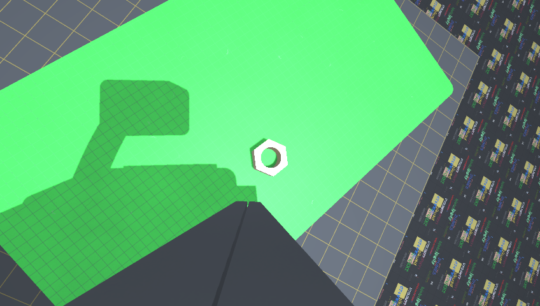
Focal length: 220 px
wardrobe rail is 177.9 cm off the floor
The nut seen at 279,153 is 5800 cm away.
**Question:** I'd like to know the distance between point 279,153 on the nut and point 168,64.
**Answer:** Close to 14.3 cm.

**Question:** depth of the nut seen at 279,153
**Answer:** It looks closer to 22.4 cm, so I'd double-check that 5800 cm.

